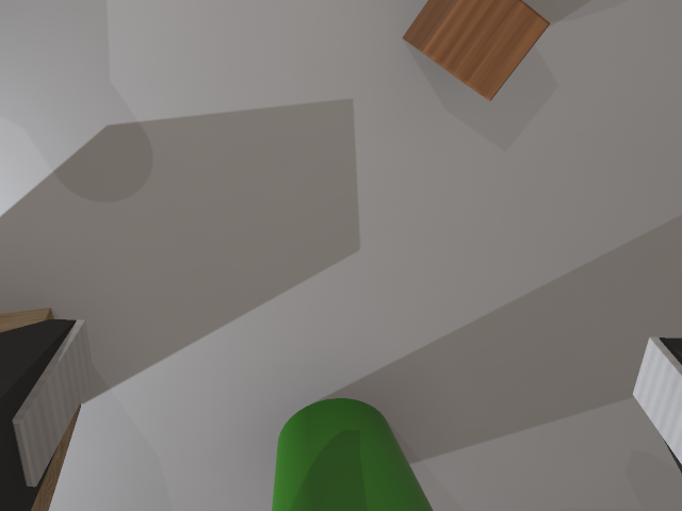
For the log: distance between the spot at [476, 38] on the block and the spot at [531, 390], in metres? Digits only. 0.185
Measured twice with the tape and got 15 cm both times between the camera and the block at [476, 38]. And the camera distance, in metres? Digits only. 0.15
